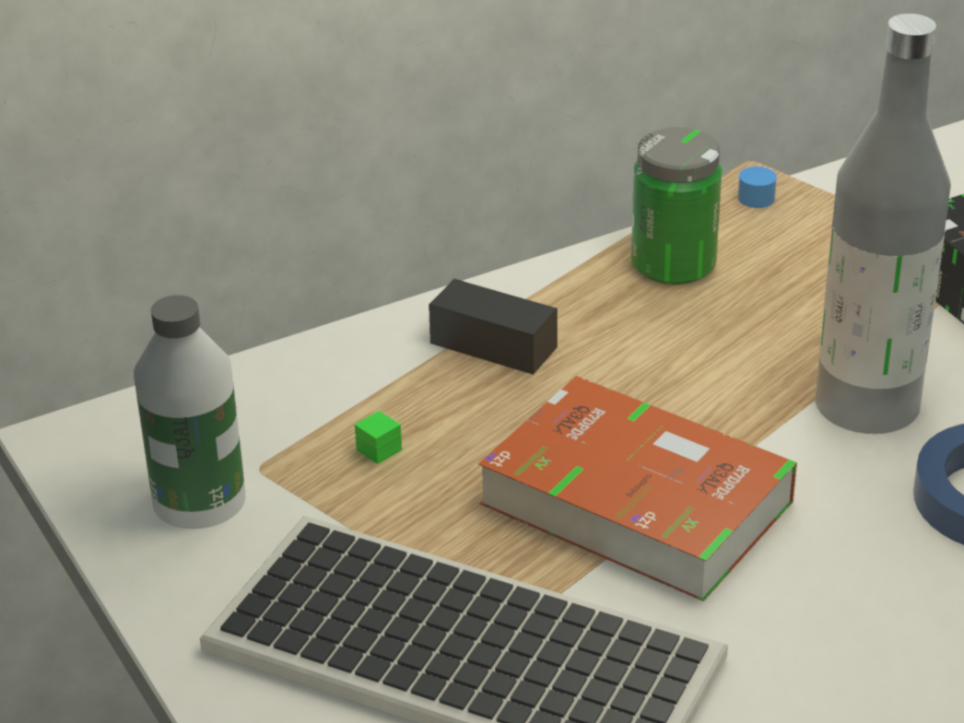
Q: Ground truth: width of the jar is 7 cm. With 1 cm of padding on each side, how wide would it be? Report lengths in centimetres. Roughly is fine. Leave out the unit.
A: 9
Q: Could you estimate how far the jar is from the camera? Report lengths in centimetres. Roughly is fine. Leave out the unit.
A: 166
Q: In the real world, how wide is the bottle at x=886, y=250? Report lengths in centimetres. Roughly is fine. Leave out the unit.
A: 8
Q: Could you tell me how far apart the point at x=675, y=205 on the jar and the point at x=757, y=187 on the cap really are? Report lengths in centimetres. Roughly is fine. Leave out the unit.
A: 16
